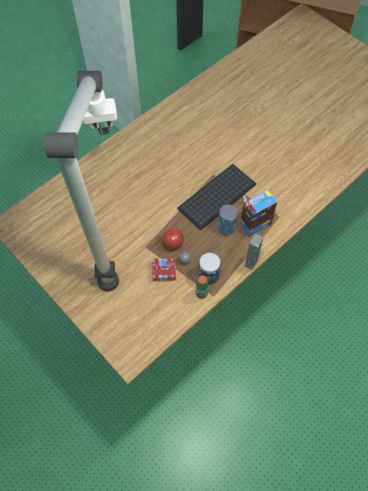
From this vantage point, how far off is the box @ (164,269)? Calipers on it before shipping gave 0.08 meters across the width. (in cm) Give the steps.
Physical size = 8.0 cm (your figure)
Endpoints: (153, 269), (175, 269)
Apparent size = 175 - 153 = 22 px
Focal length ~ 550 px
Depth = focal length * physical size / apparent size = 550 * 8.0 / 22 = 200.0 cm
